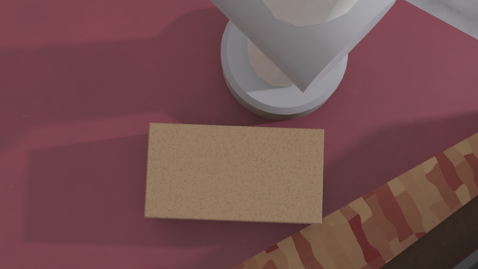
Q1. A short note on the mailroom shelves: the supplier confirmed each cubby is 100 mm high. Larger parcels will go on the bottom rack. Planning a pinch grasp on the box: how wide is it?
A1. Roughly 59 mm

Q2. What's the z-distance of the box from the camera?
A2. Roughly 430 mm

